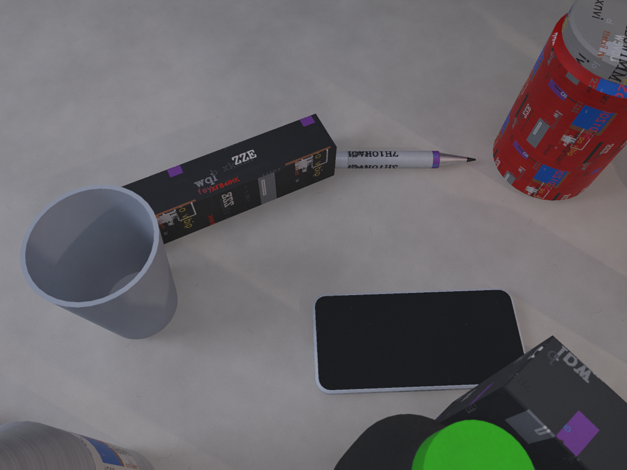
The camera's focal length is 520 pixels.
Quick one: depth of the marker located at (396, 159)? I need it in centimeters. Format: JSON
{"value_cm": 44.9}

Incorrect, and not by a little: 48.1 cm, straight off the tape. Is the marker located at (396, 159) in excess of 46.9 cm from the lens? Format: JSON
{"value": true}

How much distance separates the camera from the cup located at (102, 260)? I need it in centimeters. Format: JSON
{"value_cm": 40.3}

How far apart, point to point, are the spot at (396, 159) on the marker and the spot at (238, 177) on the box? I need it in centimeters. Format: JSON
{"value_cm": 15}

